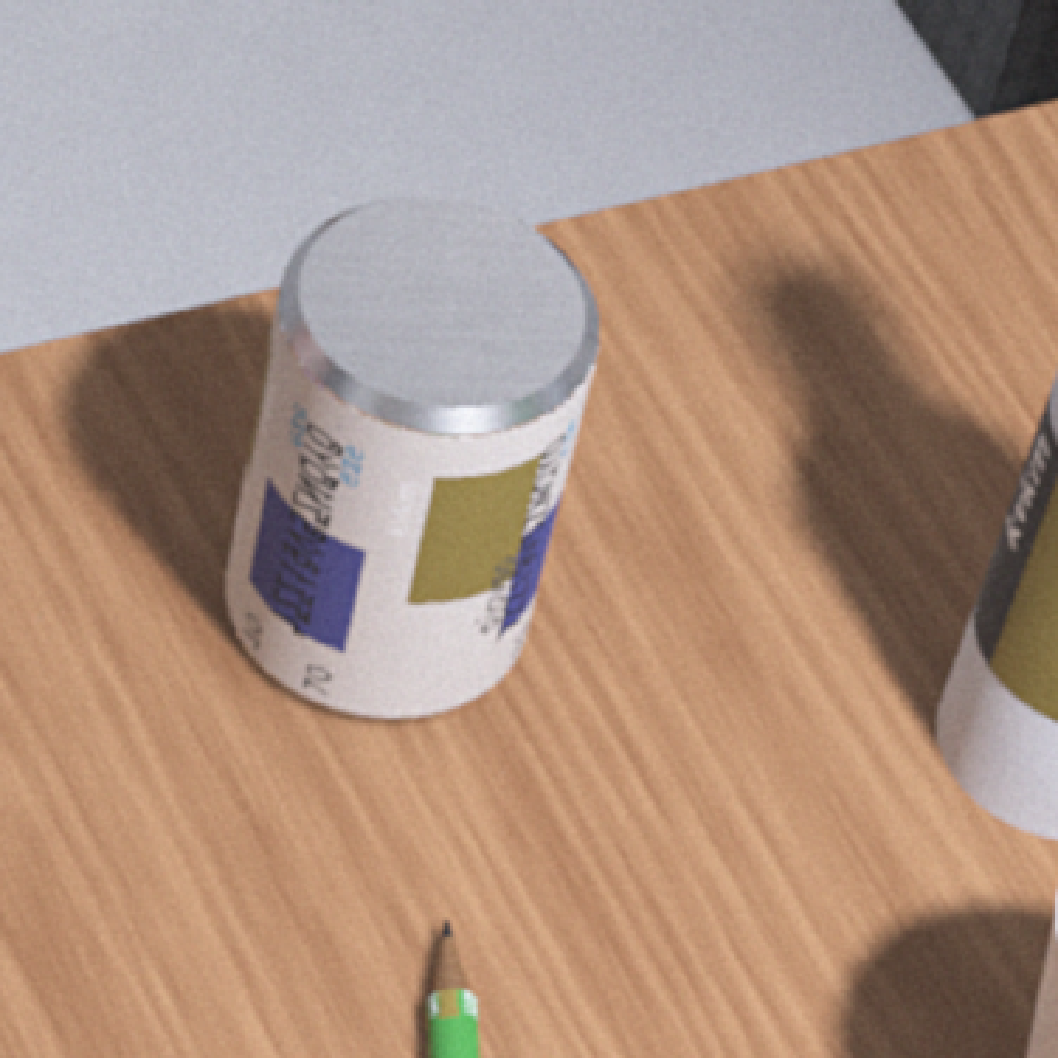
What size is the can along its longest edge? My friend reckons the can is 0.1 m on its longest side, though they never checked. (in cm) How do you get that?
Distance ≈ 128.8 cm
Edges: (340, 711), (467, 203)
Size in the image = √((467 - 340)² + (711 - 203)²) = 524 px
Focal length ≈ 5490 px
Actual size = distance × size in the image / focal length = 128.8 × 524 / 5490 = 12.3 cm
